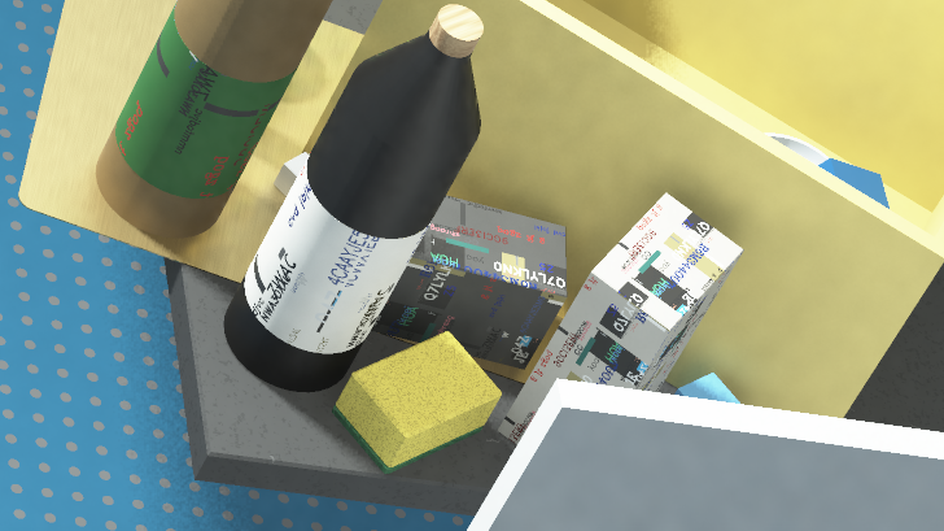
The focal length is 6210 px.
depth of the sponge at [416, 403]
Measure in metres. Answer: 3.98 meters
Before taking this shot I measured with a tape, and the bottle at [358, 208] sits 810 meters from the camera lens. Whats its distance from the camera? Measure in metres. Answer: 810 meters can't be right. It looks like about 3.89 meters.
